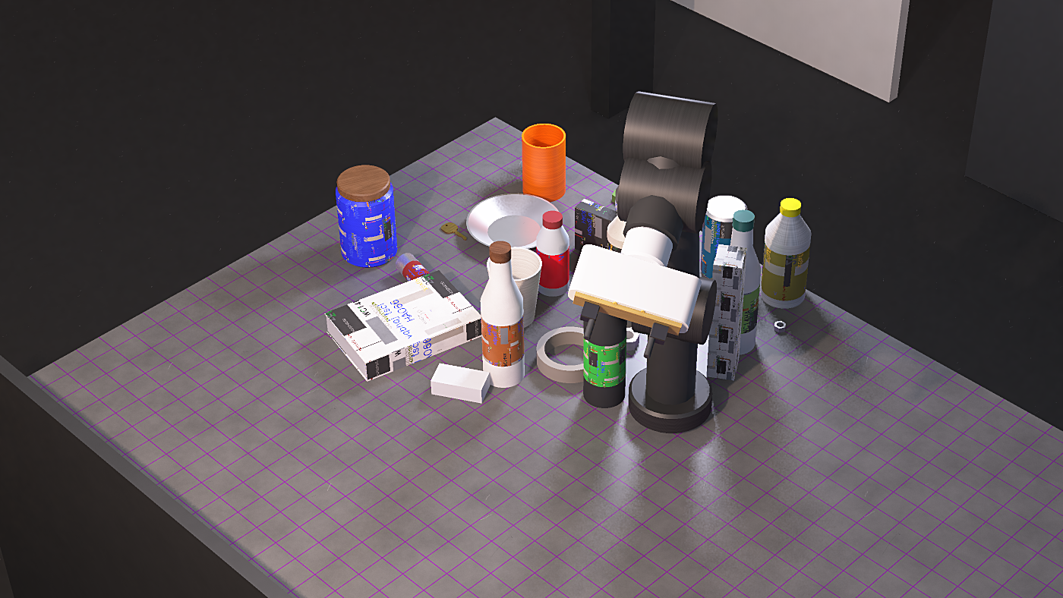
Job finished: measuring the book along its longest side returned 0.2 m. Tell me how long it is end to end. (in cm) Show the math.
Physical span = 20.0 cm (from the question)
No estimate is needed, so the answer is 20.0 cm.
